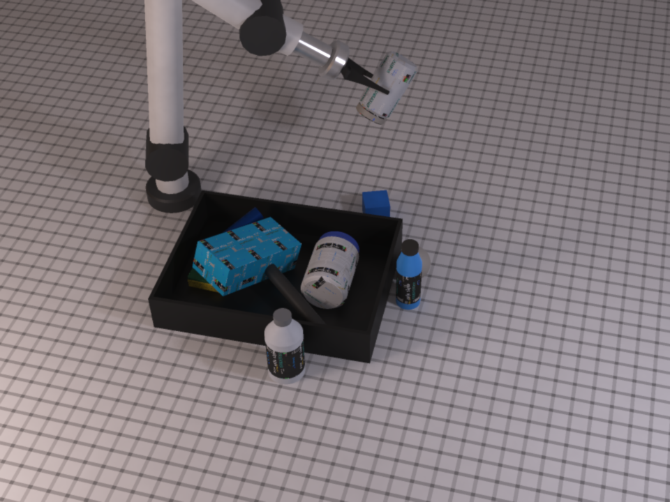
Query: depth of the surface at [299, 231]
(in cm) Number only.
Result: 207
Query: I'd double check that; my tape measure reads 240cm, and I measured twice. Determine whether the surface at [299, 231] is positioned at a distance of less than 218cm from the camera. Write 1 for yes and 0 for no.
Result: 0
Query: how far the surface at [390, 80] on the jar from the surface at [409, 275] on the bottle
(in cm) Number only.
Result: 45
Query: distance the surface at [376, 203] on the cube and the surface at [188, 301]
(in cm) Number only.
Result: 48
